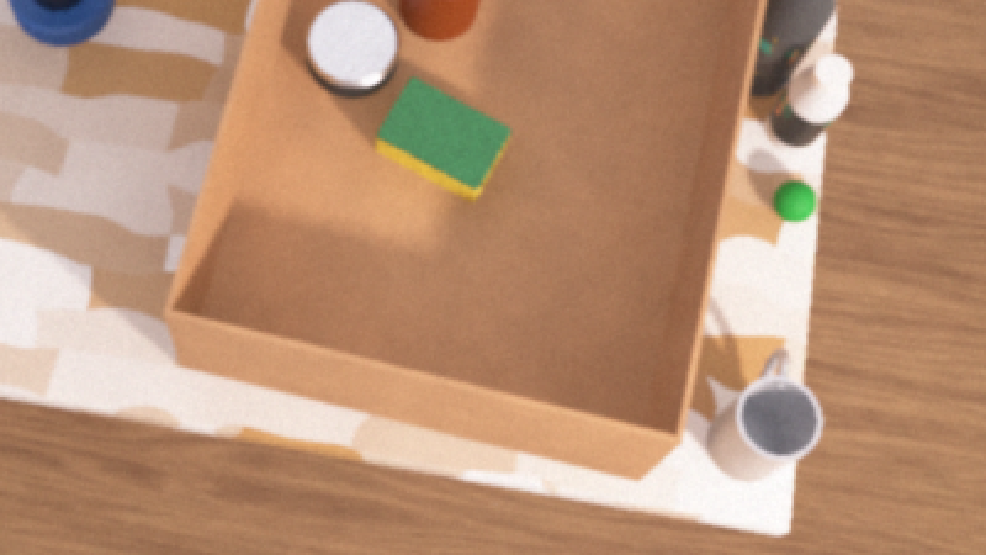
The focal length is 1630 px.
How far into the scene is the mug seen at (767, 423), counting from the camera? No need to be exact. 1.4 metres
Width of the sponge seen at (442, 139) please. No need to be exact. 0.1 metres
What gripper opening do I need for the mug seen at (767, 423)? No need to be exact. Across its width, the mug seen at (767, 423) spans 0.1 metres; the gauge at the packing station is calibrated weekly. 0.1 metres
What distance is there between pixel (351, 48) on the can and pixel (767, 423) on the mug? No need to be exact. 0.5 metres
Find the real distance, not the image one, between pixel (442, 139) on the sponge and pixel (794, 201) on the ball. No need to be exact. 0.3 metres
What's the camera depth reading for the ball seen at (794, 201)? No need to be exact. 1.5 metres
